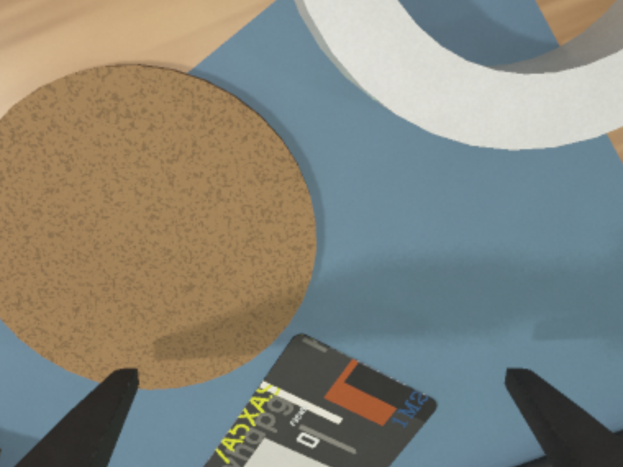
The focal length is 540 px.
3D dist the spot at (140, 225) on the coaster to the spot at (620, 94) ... 118 millimeters.
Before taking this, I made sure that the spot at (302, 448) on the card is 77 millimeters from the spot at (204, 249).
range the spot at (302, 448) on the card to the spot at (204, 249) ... 77 millimeters.
